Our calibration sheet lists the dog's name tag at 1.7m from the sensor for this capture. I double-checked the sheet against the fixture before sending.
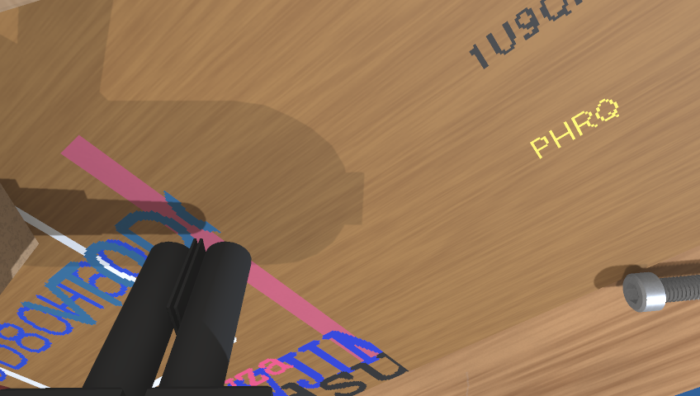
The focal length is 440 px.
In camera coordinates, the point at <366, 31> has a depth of 0.096m.
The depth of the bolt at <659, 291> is 0.138m.
